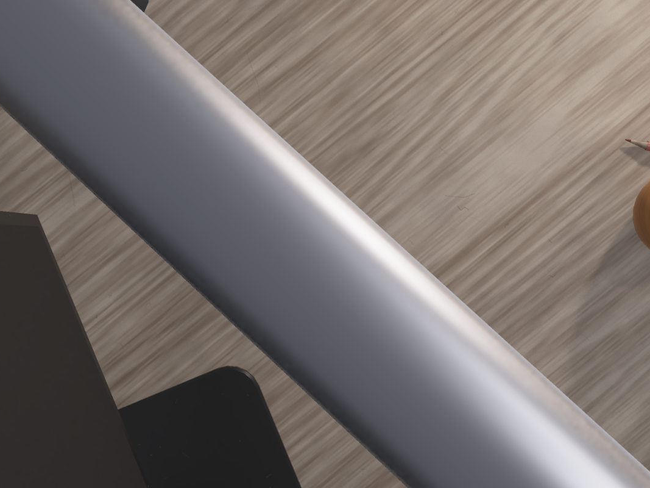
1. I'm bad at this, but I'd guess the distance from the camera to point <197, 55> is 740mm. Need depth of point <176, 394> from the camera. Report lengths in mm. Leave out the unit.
867
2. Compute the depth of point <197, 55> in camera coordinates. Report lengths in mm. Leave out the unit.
877
